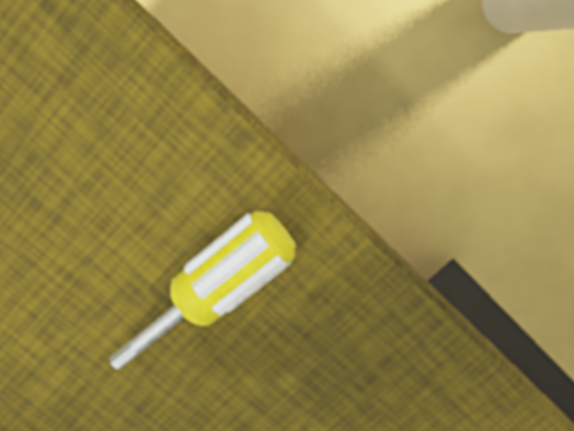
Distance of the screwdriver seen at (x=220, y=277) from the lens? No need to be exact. About 0.19 meters
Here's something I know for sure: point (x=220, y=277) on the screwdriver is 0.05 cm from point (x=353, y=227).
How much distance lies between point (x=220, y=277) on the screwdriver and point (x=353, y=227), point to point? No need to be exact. It looks closer to 0.05 meters, so I'd double-check that 0.05 cm.
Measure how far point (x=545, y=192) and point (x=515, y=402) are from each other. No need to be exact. About 0.7 meters
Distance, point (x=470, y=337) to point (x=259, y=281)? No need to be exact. About 0.09 meters
